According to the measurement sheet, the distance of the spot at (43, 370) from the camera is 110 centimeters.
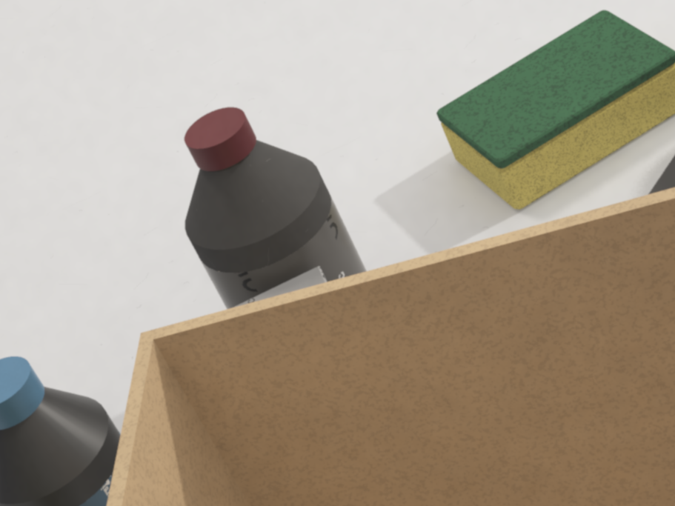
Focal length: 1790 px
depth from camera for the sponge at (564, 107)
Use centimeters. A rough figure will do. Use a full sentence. The range from the camera to the sponge at (564, 107) is 104 centimeters.
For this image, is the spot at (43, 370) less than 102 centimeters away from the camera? no
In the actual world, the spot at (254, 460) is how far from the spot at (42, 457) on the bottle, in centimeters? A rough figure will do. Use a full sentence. The spot at (42, 457) on the bottle and the spot at (254, 460) are 19 centimeters apart.
